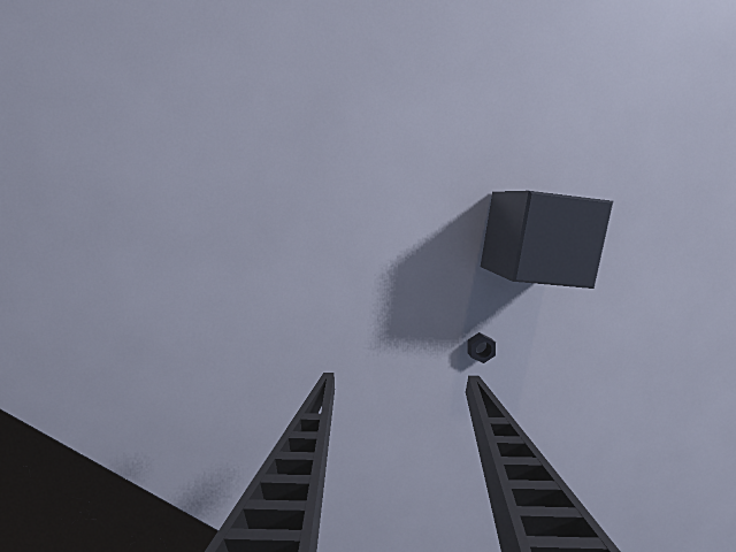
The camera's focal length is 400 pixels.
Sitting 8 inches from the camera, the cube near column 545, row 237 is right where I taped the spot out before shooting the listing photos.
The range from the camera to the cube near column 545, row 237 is 8 inches.
